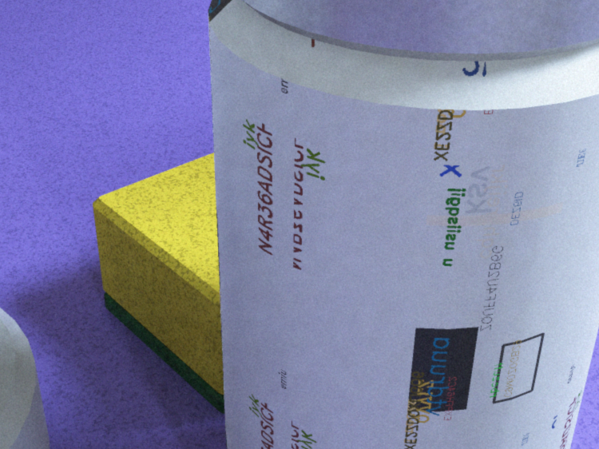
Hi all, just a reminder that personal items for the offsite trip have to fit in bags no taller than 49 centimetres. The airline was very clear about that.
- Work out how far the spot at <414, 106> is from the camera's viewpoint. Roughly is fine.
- 13 centimetres.
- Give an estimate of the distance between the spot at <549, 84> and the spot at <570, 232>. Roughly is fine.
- 3 centimetres.
